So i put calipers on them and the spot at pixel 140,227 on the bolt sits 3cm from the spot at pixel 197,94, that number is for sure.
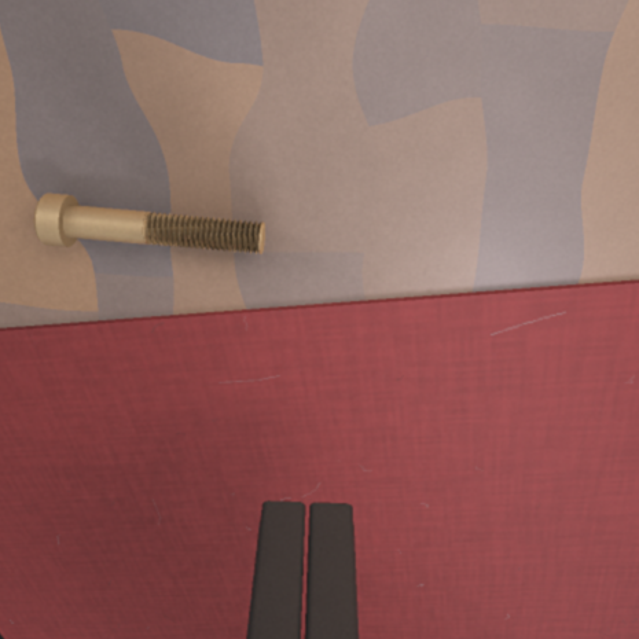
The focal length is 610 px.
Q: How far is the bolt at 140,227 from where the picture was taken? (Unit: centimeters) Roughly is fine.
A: 13cm
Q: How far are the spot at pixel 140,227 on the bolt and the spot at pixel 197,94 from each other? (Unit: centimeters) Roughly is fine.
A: 3cm
